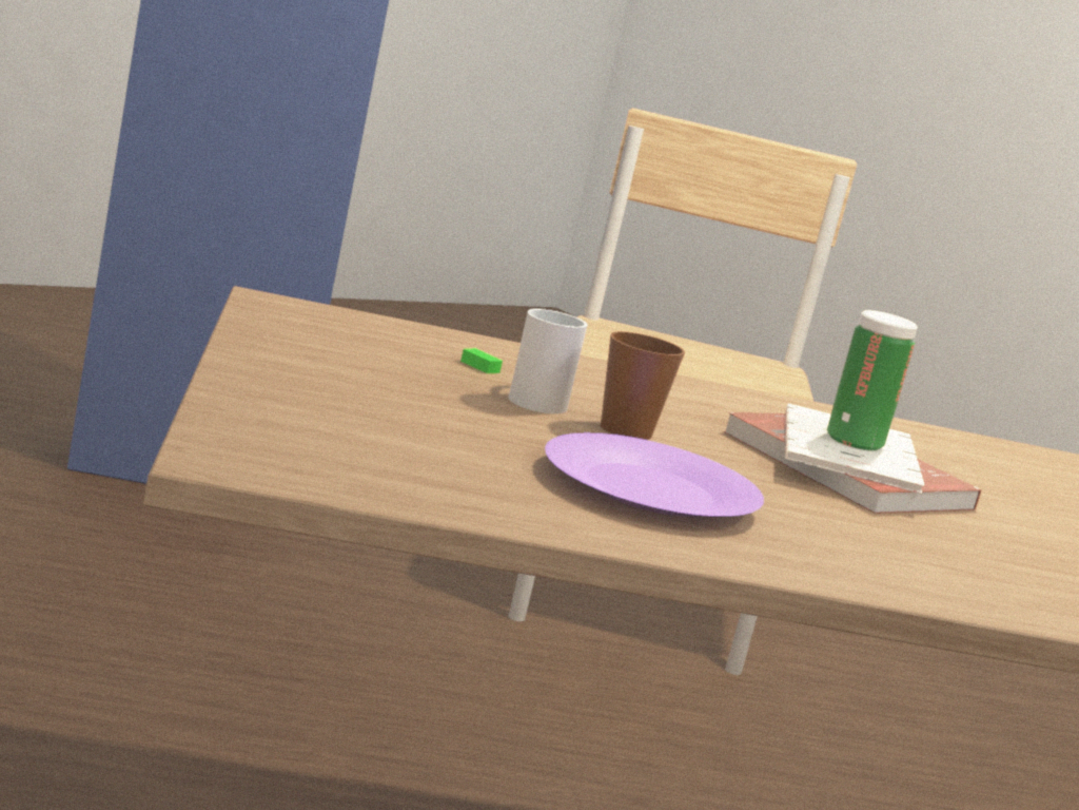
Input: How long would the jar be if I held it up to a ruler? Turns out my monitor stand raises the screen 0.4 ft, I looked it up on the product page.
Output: About 0.5 ft.
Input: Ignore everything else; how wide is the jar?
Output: Roughly 0.2 ft.
